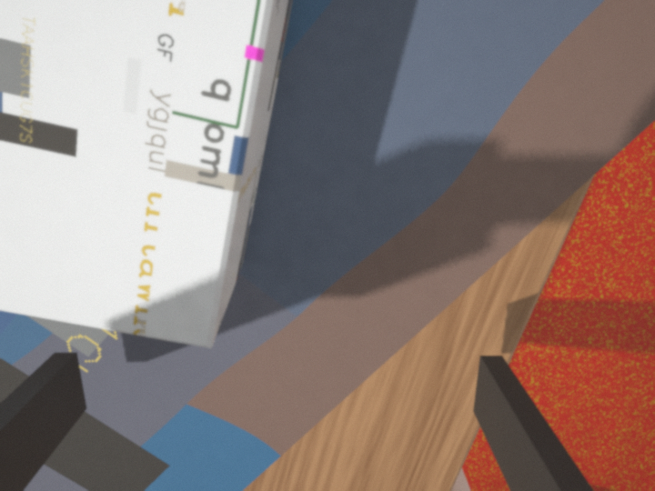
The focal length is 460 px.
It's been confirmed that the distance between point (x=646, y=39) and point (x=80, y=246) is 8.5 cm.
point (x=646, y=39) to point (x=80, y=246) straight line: 8.5 cm
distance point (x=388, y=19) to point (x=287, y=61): 1.6 cm
